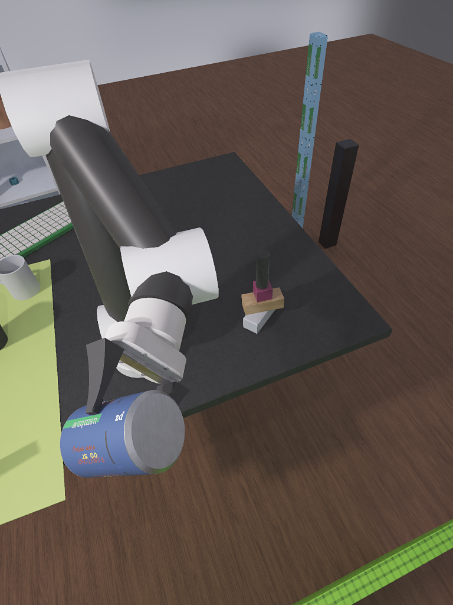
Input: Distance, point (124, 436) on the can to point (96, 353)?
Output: 98 millimeters
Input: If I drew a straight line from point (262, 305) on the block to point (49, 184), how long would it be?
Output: 1236 millimeters
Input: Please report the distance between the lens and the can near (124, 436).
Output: 313 millimeters
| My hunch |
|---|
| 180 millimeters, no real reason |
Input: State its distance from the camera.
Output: 313 millimeters
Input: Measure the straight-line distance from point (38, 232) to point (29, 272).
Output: 222 millimeters
